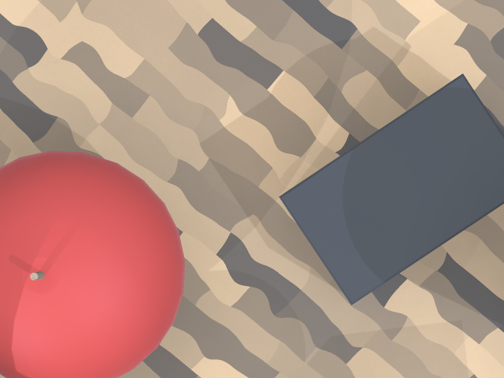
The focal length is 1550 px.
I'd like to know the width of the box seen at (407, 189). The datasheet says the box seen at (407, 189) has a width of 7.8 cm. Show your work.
Actual size ≈ 7.8 cm (from the question)
Answer: 7.8 cm
